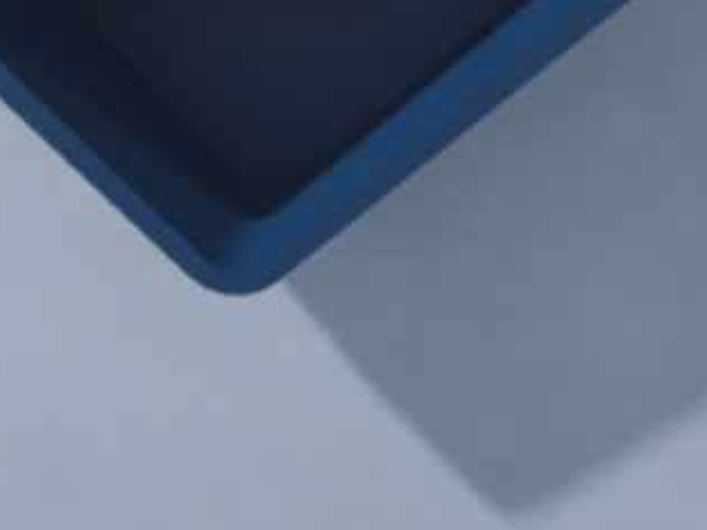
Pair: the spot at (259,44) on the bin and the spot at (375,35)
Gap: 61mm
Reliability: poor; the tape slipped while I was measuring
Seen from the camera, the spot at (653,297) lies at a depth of 216mm.
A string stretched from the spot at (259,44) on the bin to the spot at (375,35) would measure 31mm.
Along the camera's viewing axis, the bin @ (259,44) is 185mm out.
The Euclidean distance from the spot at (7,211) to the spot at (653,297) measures 202mm.
